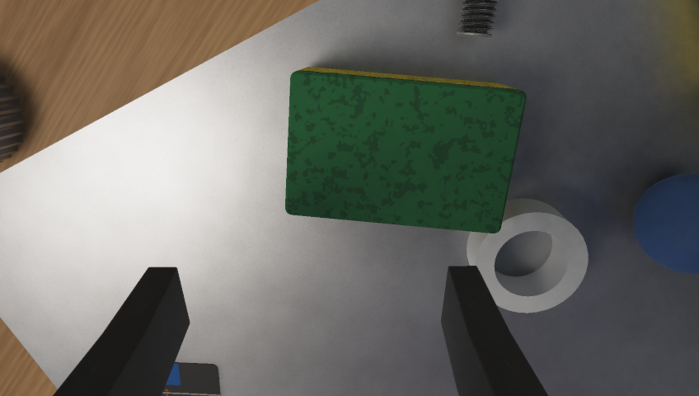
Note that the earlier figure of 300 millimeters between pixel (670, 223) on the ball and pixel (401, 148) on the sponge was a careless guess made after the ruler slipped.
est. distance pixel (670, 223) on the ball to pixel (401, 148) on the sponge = 110 millimeters
